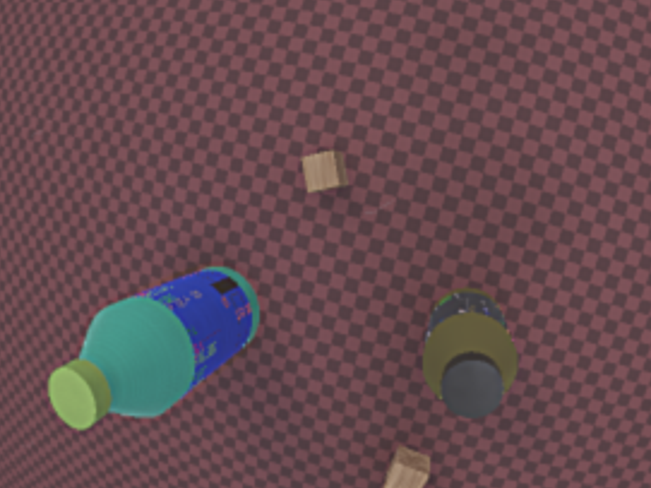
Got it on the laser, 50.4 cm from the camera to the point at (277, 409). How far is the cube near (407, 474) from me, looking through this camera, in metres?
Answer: 0.444 meters.
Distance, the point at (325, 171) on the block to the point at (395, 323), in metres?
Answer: I get 0.151 meters.
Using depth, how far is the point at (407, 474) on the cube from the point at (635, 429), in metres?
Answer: I get 0.234 meters.
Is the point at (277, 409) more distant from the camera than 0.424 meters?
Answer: Yes.
